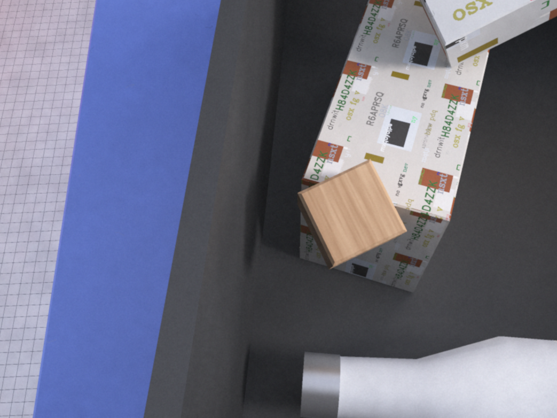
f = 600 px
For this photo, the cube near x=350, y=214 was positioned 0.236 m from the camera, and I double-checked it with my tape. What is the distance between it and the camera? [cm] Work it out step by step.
Distance from the camera = 23.6 cm (your figure)
No estimate is needed, so the answer is 23.6 cm.
